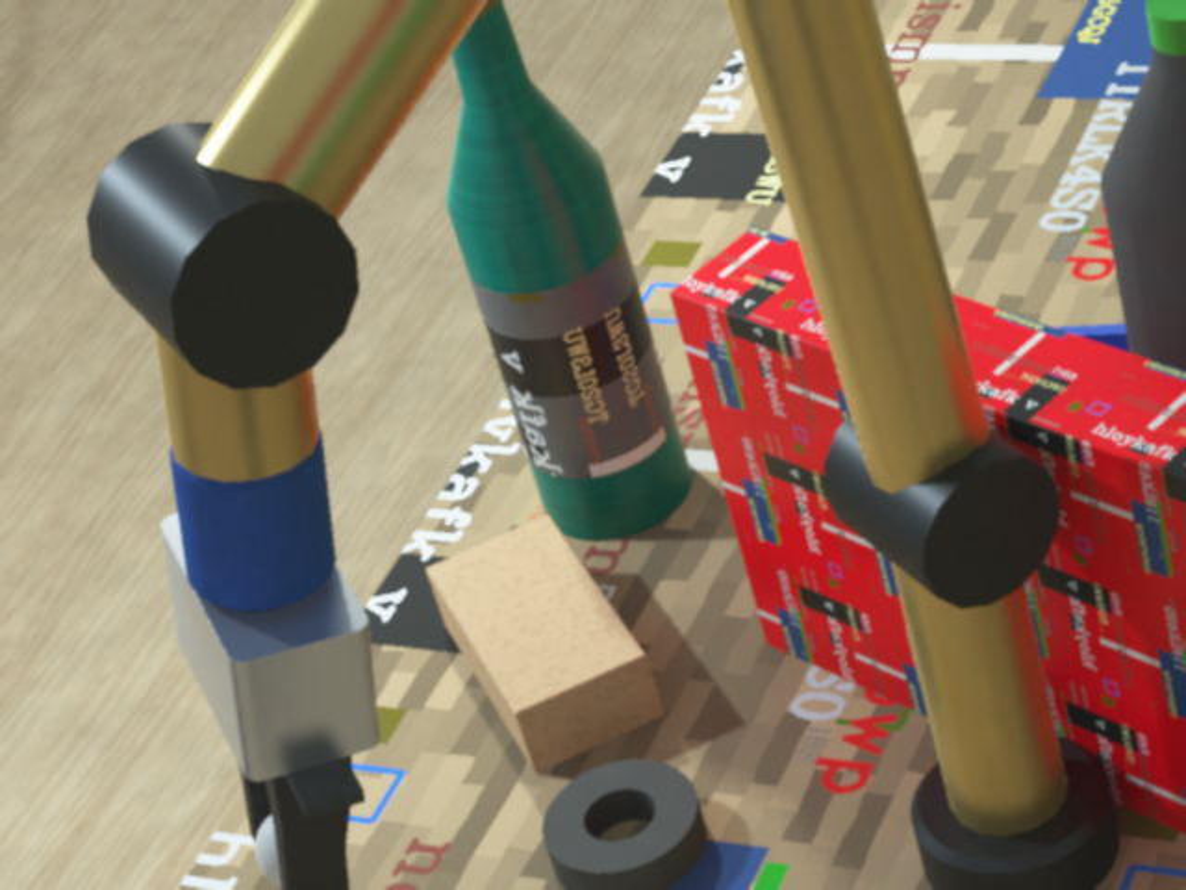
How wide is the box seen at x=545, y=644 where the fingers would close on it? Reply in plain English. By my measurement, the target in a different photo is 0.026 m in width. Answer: It measures about 0.07 m.
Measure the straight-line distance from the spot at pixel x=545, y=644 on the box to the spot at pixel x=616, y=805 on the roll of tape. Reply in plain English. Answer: About 0.09 m, straight-line.
